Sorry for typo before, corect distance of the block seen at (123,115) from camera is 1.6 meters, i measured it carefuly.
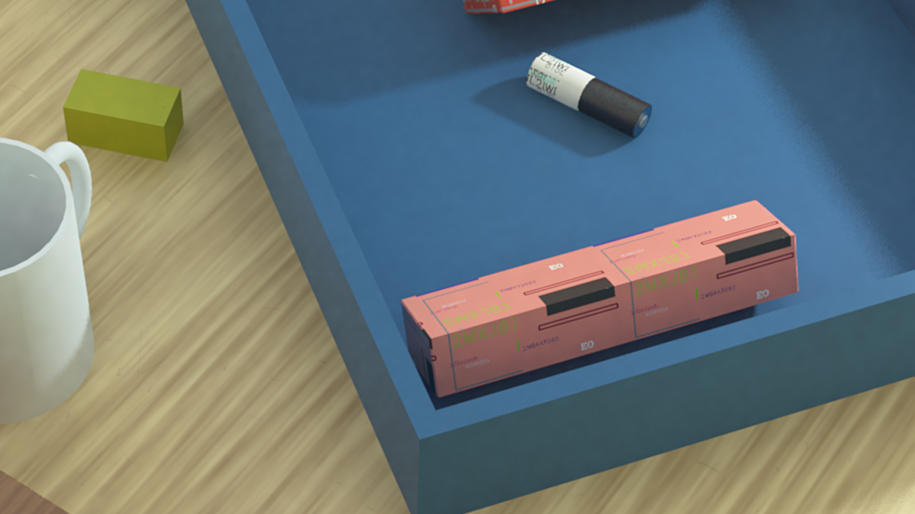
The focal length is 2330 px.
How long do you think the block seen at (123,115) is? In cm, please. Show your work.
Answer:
Depth = 160.0 cm, as given
Endpoints: (64, 104), (182, 126)
Size in the image = sqrt((182 - 64)^2 + (126 - 104)^2) = 120 px
Physical size = depth * size in the image / focal length = 160.0 * 120 / 2330 = 8.2 cm
